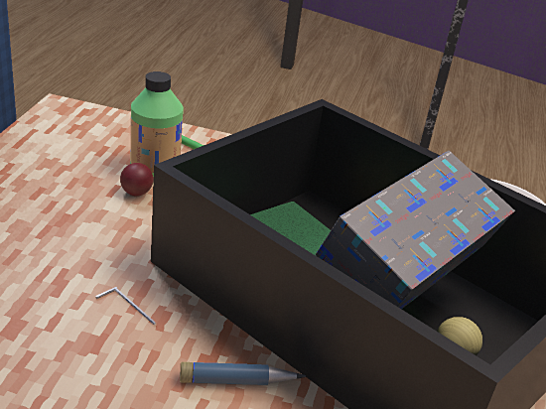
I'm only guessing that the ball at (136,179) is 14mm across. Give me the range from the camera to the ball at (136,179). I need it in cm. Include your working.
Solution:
Real size ≈ 3.8 cm
Edges: (125, 167), (148, 190)
Size in the image = √((148 - 125)² + (190 - 167)²) = 33 px
Focal length ≈ 770 px
Depth = focal length × real size / size in the image = 770 × 3.8 / 33 = 88.7 cm
